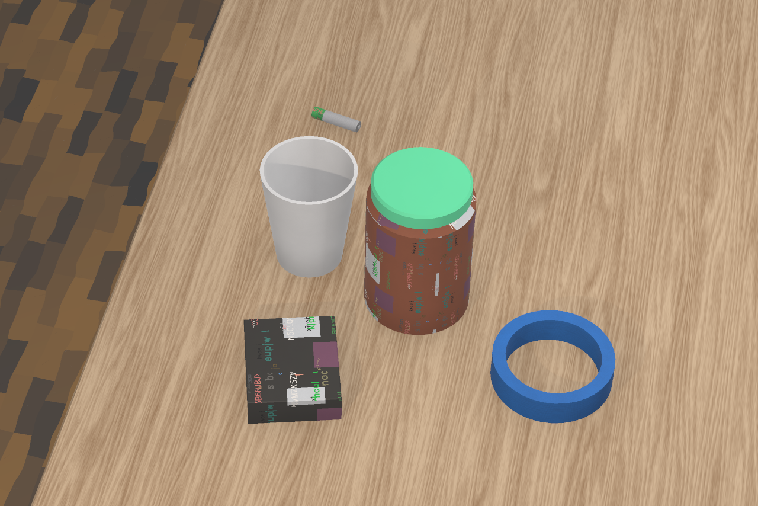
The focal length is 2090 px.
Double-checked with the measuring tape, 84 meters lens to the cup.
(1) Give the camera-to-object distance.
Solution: It looks closer to 1.67 meters, so I'd double-check that 84 meters.
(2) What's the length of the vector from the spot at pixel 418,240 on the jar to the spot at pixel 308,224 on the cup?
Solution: roughly 0.11 meters
